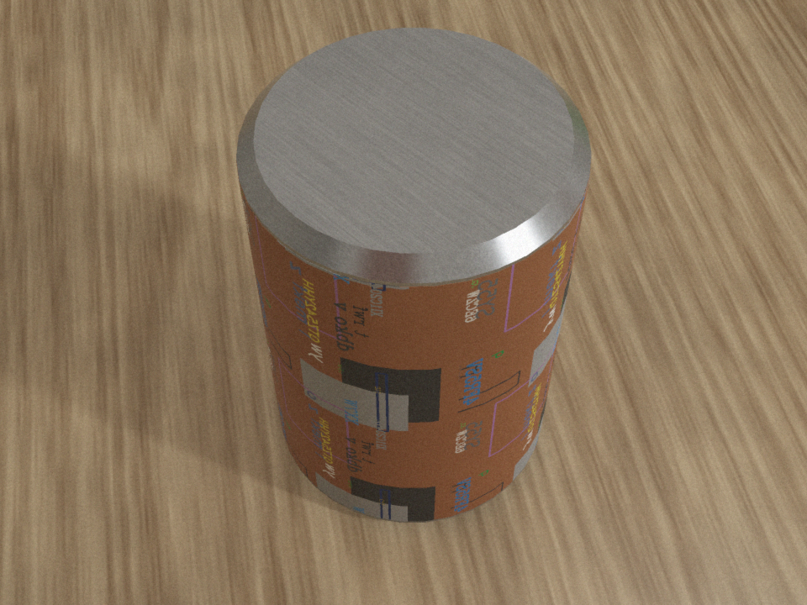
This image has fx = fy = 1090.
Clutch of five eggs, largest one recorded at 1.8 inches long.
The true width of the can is 2.7 inches.
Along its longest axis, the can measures 4.9 inches.
